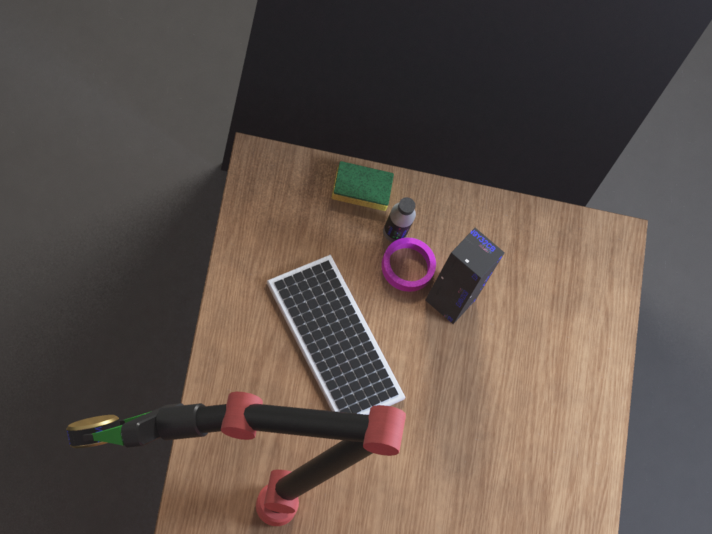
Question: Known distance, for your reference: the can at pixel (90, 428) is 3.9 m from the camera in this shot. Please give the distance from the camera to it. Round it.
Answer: 3.9 m.

